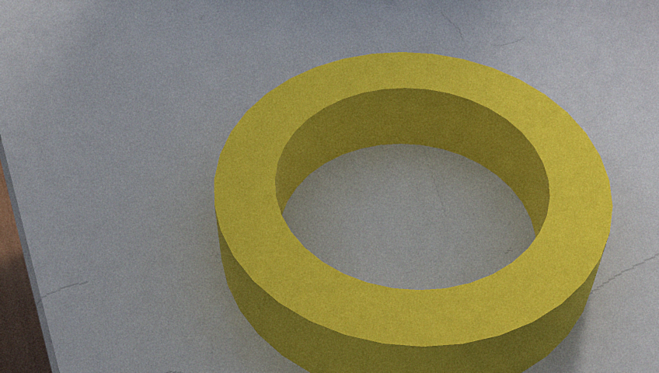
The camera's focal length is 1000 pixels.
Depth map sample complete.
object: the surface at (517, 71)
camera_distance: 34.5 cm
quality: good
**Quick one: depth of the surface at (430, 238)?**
29.4 cm

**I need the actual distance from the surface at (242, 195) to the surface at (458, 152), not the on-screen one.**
7.9 cm

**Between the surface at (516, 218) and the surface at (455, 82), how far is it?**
4.5 cm

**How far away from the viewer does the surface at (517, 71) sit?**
34.5 cm

